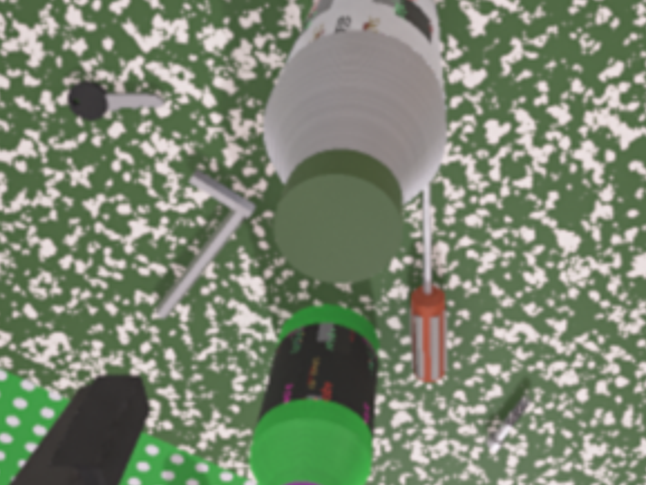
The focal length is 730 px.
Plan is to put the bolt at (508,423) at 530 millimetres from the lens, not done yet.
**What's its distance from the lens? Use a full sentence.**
Seen from the camera, the bolt at (508,423) lies at a depth of 429 millimetres.

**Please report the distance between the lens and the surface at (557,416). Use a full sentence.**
Seen from the camera, the surface at (557,416) lies at a depth of 432 millimetres.

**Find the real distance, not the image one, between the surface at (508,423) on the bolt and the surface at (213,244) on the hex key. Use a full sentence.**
Measured point to point, the surface at (508,423) on the bolt and the surface at (213,244) on the hex key are 197 millimetres apart.

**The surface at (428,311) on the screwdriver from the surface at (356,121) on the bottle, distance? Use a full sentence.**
As the crow flies, the surface at (428,311) on the screwdriver to the surface at (356,121) on the bottle is 207 millimetres.

